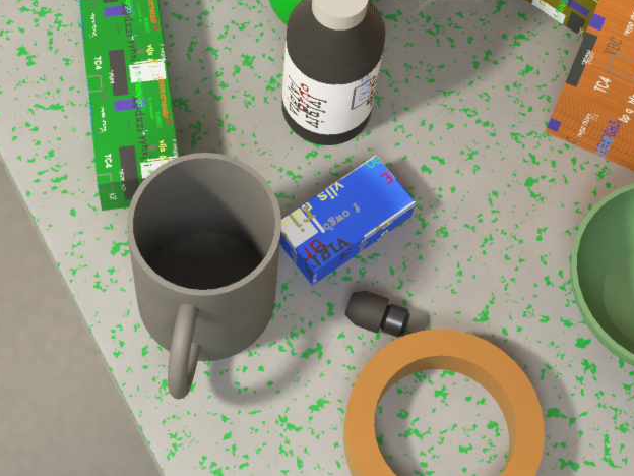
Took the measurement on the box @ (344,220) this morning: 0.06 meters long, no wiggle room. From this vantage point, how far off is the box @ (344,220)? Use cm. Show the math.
Physical span = 6.0 cm (as stated)
Edges: (290, 257), (397, 182)
Span in the image = sqrt((397 - 290)^2 + (257 - 182)^2) = 131 px
Focal length: about 1510 px
Distance = focal length * physical span / span in the image = 1510 * 6.0 / 131 = 69.2 cm
